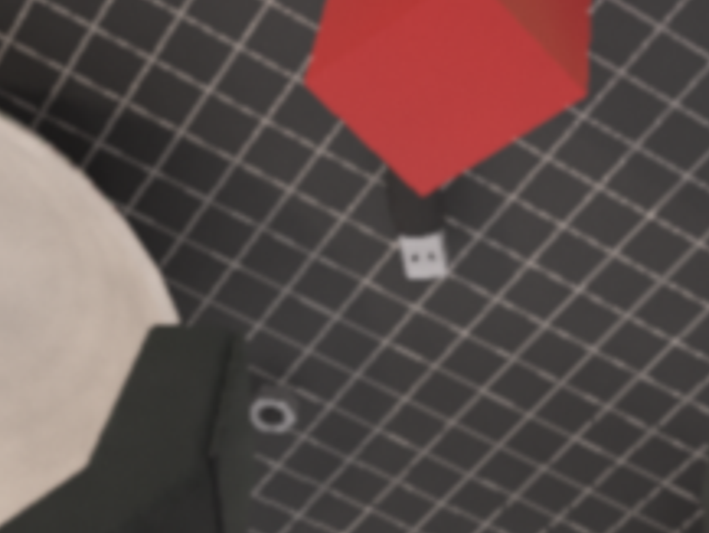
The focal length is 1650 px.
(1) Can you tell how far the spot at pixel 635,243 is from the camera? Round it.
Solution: The depth is 0.34 metres.
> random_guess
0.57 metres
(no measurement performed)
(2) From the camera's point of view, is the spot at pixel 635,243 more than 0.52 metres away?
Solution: no
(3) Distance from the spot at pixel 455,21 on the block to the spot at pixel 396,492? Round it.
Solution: That's roughly 0.17 metres.
